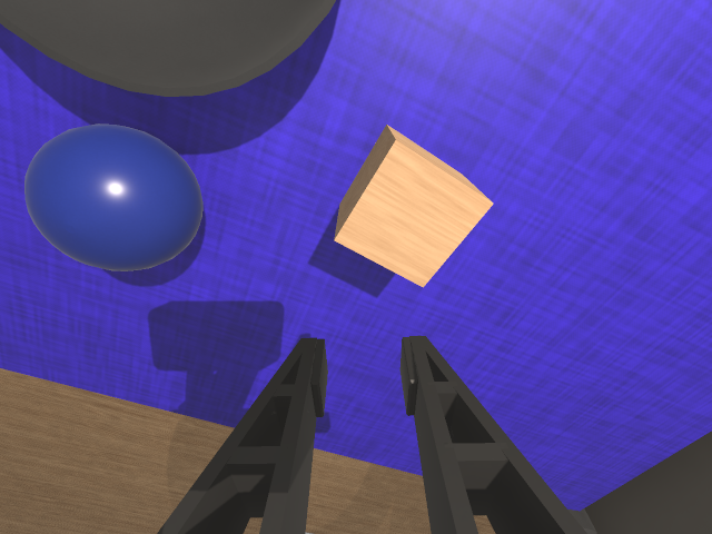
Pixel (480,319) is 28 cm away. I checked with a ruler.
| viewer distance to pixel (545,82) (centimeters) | 19 |
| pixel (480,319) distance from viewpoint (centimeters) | 28 |
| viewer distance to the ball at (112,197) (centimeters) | 15.1 |
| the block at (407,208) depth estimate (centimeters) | 16.7 |
